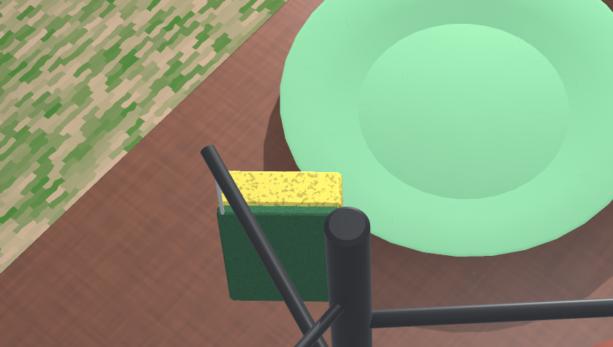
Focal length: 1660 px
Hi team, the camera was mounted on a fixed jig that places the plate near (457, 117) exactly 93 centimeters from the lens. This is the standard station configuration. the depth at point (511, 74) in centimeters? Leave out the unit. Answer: 94.4
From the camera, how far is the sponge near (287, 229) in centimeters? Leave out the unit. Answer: 75.4
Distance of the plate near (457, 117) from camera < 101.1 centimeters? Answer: yes
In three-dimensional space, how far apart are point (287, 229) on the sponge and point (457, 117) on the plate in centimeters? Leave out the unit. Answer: 20.7
